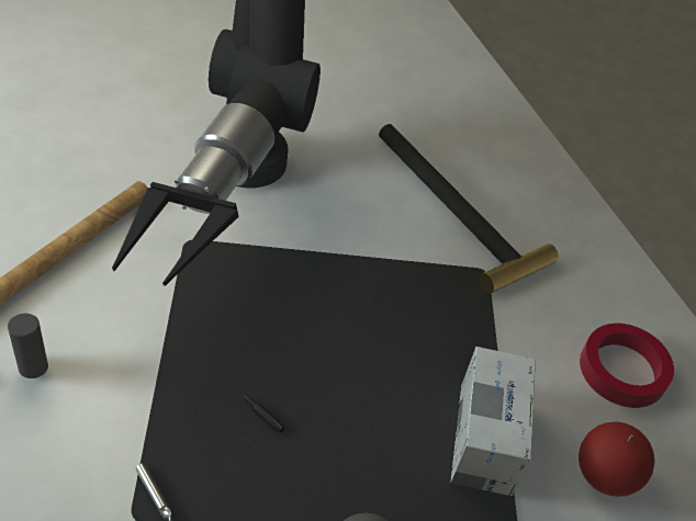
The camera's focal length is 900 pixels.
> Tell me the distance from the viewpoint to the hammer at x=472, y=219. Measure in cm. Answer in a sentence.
Measured from the camera, the hammer at x=472, y=219 is 115.1 cm away.
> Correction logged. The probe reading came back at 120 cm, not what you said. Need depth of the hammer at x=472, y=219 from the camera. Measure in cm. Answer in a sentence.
The distance between the lens and the hammer at x=472, y=219 is 120 cm.
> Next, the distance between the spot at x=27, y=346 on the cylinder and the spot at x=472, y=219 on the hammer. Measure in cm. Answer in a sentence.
Between the spot at x=27, y=346 on the cylinder and the spot at x=472, y=219 on the hammer, the distance is 58.1 cm.
